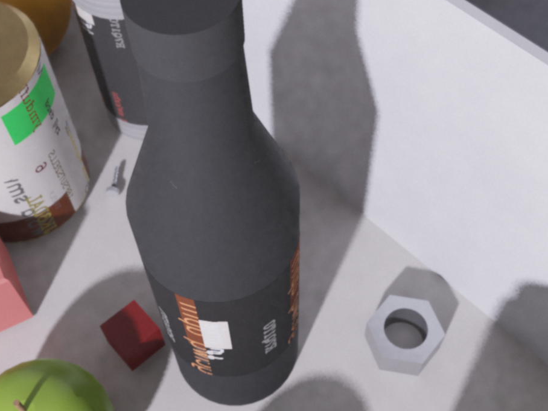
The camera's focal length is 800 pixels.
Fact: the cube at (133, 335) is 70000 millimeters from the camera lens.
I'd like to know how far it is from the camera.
70000 millimeters can't be right. It looks like about 374 millimeters.
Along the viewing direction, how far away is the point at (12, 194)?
385 millimeters
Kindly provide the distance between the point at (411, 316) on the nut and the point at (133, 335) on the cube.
134 millimeters
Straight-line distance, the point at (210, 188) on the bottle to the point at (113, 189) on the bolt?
207 millimeters
